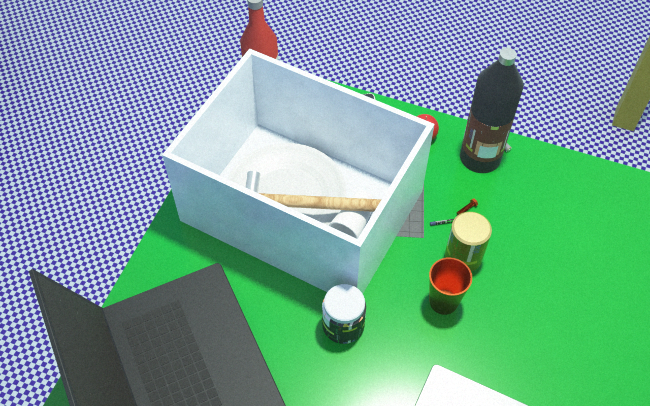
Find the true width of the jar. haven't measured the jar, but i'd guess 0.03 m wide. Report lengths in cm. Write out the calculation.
Distance ~ 142.6 cm
Edge pixels: (322, 314), (365, 314)
Size in pixels = 365 - 322 = 43 px
Focal length ~ 810 px
Physical size = distance * size in pixels / focal length = 142.6 * 43 / 810 = 7.6 cm
